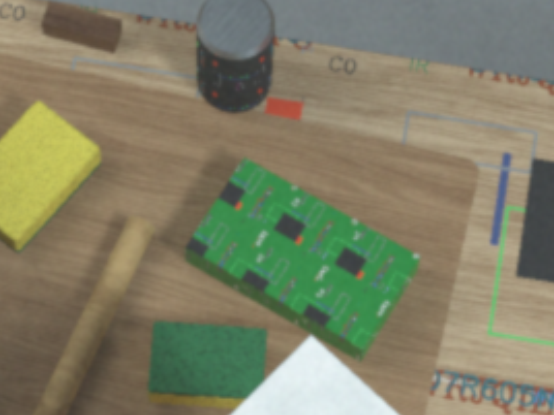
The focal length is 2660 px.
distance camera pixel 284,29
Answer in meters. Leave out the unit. 3.14
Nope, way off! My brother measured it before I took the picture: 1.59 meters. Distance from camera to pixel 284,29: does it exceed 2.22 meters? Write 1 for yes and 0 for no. 0
